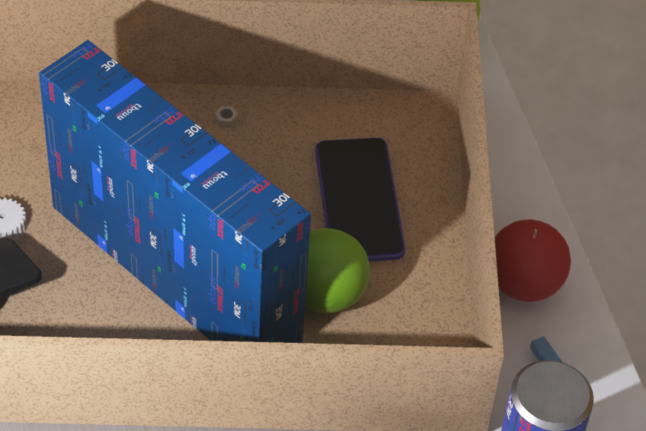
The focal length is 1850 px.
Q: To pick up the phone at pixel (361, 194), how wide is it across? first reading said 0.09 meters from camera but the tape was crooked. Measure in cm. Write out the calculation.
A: Depth ≈ 173.5 cm
Edge pixels: (323, 206), (395, 193)
Apparent size = √((395 − 323)² + (206 − 193)²) = 73 px
Physical size = depth × apparent size / focal length = 173.5 × 73 / 1850 = 6.8 cm
